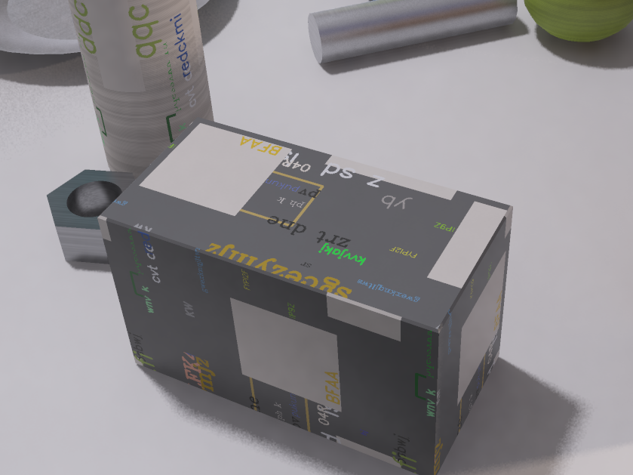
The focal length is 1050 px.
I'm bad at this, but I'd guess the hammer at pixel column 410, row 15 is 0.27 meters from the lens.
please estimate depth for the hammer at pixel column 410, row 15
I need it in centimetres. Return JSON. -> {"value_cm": 55.4}
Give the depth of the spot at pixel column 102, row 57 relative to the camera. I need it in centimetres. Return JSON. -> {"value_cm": 44.4}
